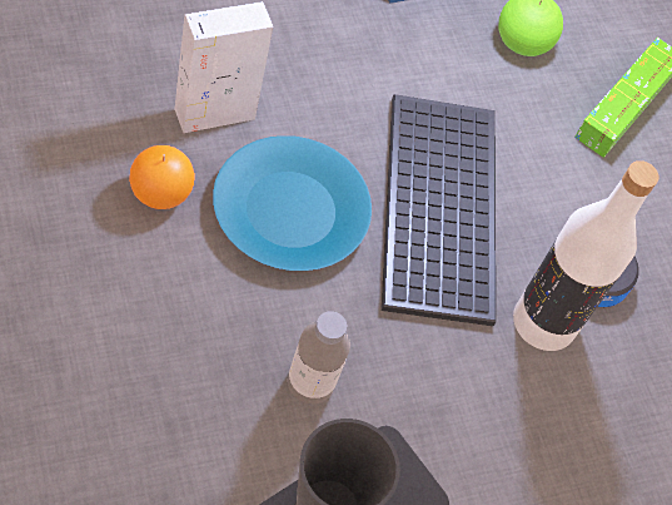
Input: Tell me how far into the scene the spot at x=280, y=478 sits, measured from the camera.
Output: 4 feet
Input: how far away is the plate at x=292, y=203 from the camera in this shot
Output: 5 feet
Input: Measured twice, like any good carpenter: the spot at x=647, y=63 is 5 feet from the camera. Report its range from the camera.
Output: 5 feet
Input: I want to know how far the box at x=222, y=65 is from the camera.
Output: 4 feet
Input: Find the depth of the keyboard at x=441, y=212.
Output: 5 feet
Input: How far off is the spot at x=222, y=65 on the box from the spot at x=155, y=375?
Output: 1 foot
